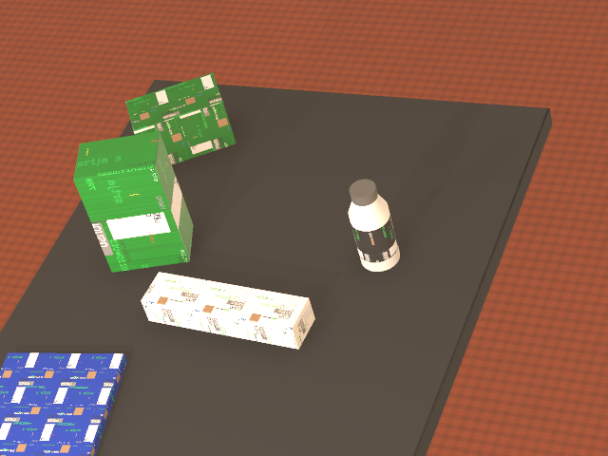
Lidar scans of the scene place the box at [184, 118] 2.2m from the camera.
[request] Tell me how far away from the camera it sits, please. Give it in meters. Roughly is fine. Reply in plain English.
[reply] The scene depth at the box at [184, 118] is 2.2m.
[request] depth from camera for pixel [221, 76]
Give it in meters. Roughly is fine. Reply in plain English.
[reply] Pixel [221, 76] is at a depth of 3.5m.
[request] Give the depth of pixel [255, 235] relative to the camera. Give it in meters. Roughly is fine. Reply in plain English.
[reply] Pixel [255, 235] is at a depth of 2.1m.
